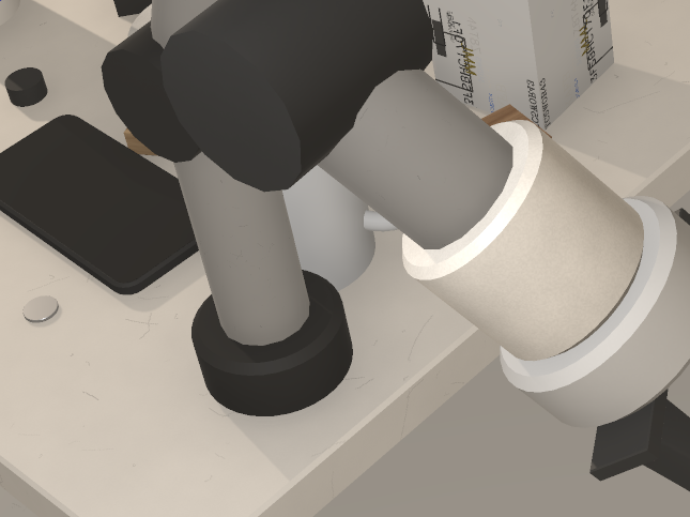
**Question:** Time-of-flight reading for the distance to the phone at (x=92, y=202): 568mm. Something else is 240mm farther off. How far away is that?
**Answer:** 808mm

